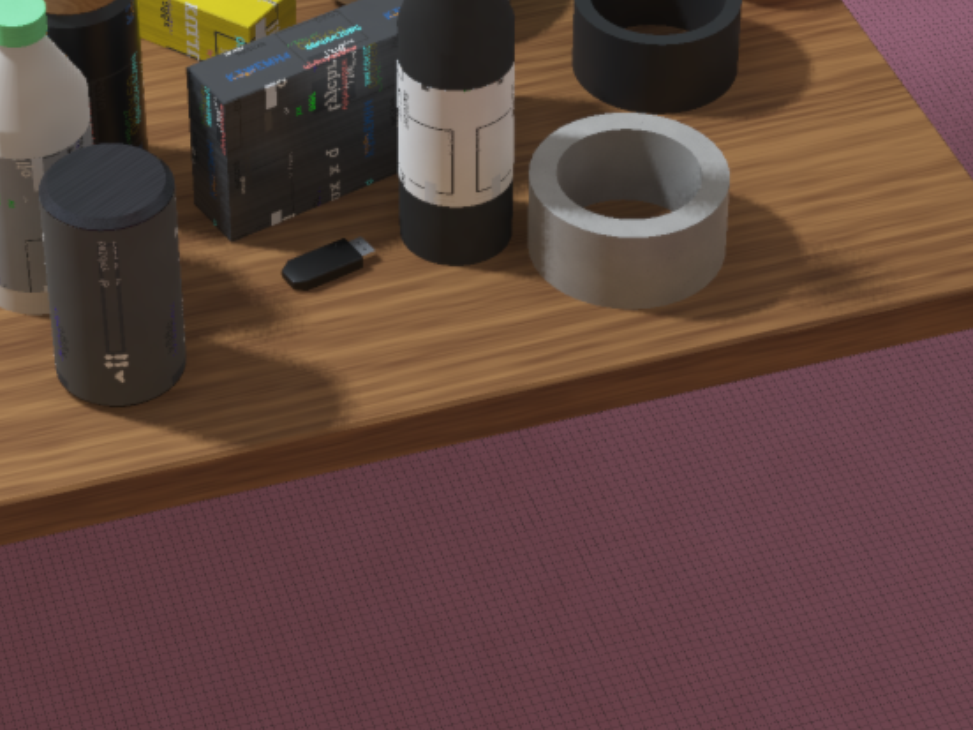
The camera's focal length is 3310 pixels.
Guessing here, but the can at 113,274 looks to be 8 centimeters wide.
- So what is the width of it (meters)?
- about 0.06 m
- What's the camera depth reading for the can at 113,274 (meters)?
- about 1.6 m
